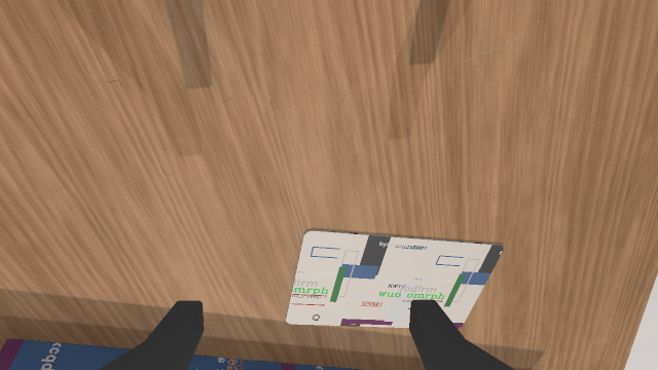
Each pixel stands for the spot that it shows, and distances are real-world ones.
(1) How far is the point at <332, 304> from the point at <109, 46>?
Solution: Close to 131 mm.
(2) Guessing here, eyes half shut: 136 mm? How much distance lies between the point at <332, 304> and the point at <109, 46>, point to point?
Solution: Just about 131 mm.
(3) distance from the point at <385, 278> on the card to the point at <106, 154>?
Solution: Straight line: 117 mm.
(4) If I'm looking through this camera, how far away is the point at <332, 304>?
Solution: Maybe 191 mm.
